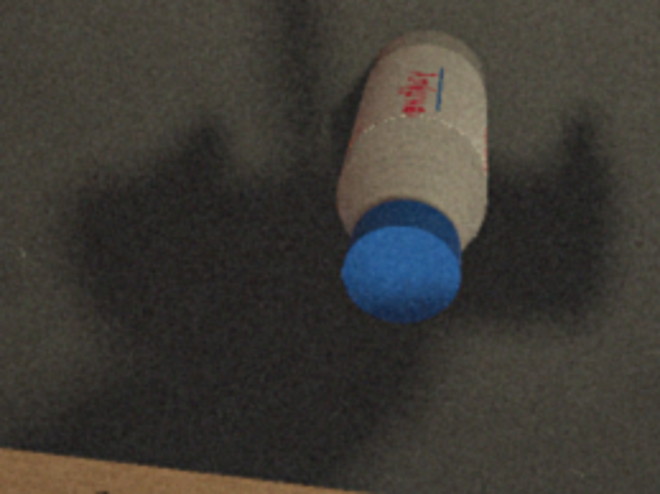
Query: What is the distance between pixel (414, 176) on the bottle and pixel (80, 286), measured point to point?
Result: The distance is about 20.9 cm.
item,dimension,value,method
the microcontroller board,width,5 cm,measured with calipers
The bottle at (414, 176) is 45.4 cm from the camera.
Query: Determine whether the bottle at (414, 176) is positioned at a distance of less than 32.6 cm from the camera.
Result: No.
